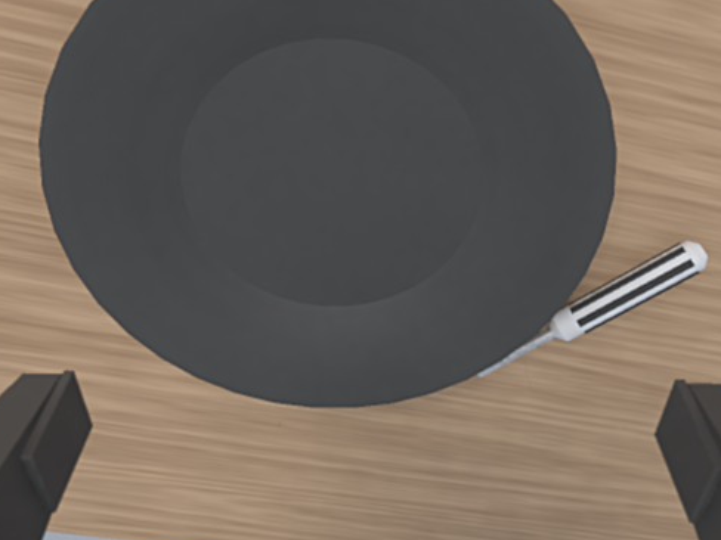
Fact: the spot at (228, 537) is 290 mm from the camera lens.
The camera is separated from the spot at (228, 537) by 290 mm.
